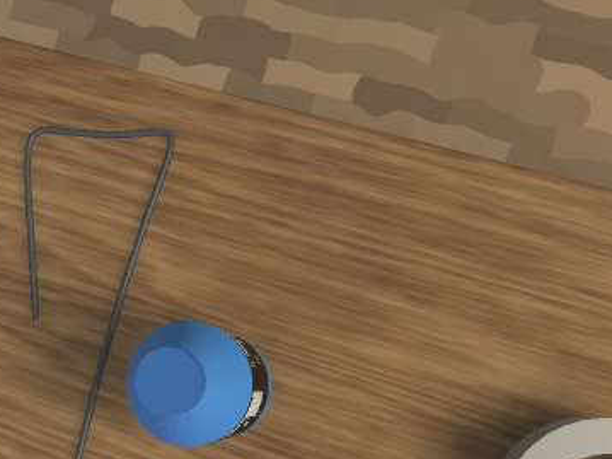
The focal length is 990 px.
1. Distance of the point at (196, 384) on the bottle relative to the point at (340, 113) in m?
Just about 0.9 m.
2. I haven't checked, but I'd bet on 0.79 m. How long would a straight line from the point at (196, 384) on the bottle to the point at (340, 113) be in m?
About 0.9 m apart.
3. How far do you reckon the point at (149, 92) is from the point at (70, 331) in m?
I get 0.156 m.
